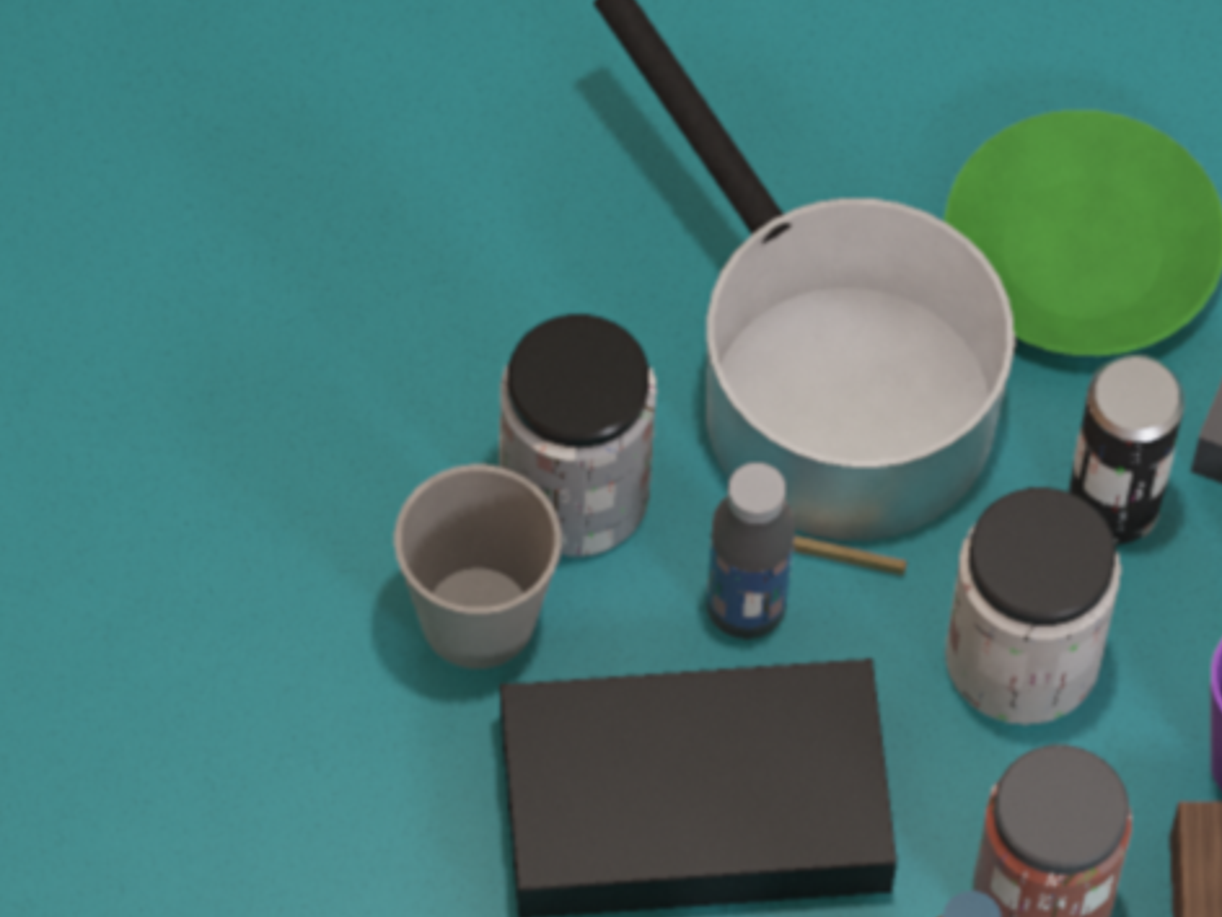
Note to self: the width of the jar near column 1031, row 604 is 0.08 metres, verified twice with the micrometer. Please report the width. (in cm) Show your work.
True span = 8.0 cm (given)
So the width is 8.0 cm.
